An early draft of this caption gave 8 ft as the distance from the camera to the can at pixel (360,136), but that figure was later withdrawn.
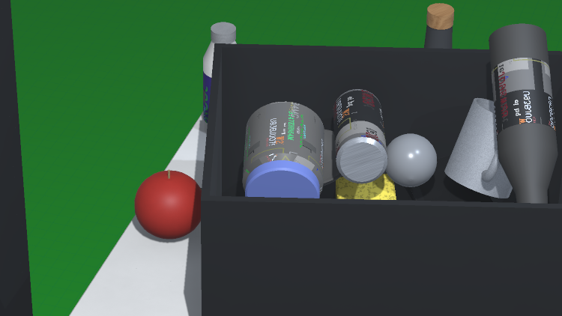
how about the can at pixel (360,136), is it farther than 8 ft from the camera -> Nope.
